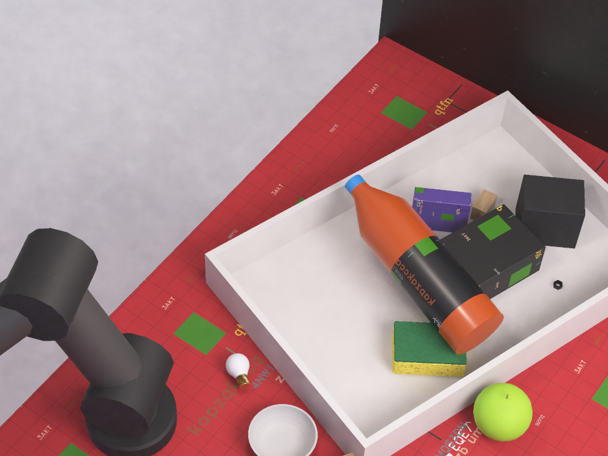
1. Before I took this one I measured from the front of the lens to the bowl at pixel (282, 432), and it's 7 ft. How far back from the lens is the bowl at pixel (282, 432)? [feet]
7 ft
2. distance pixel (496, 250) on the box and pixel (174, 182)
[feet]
4 ft
